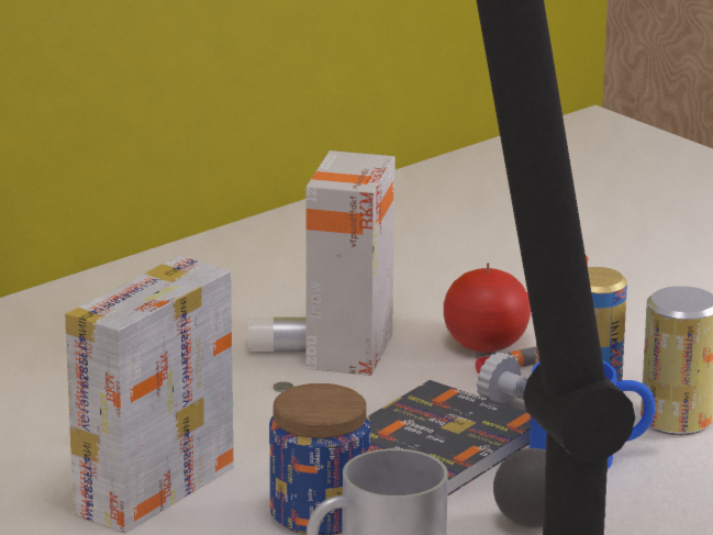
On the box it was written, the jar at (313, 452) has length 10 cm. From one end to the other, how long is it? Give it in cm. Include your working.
Physical size = 10.0 cm (given)
No estimate is needed, so the answer is 10.0 cm.
